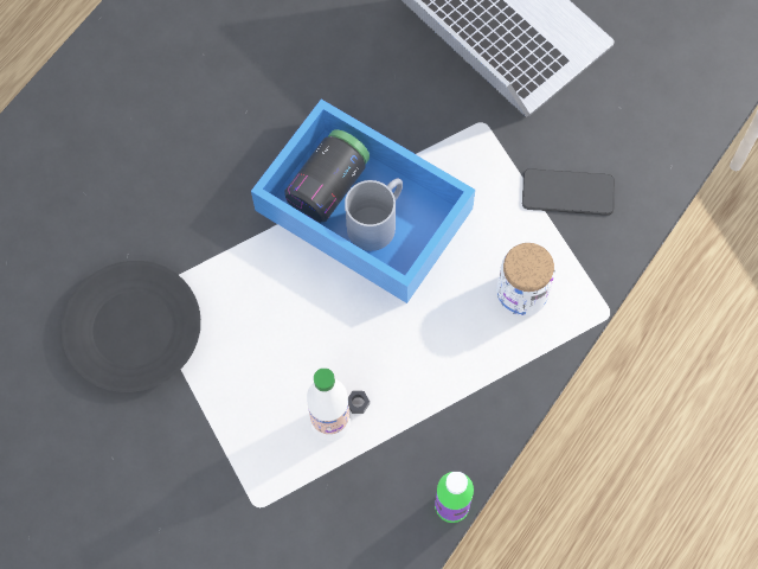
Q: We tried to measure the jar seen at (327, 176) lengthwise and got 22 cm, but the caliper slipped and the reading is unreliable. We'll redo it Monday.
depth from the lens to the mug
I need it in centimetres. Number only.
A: 226
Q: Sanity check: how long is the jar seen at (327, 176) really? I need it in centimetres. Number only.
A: 15
